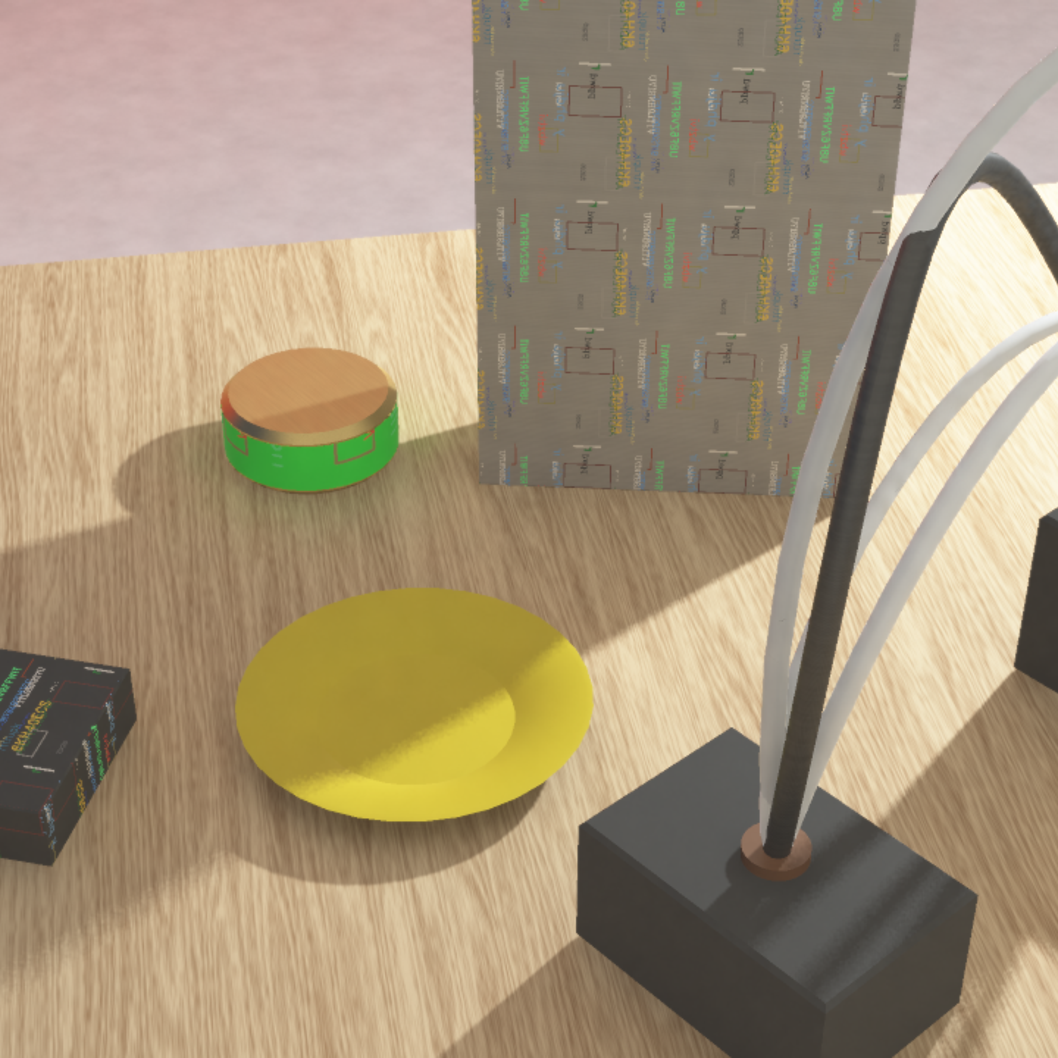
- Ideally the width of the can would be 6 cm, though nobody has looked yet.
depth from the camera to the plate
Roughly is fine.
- The plate sits about 90 cm away.
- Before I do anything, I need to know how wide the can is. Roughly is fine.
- Looks like 8 cm.
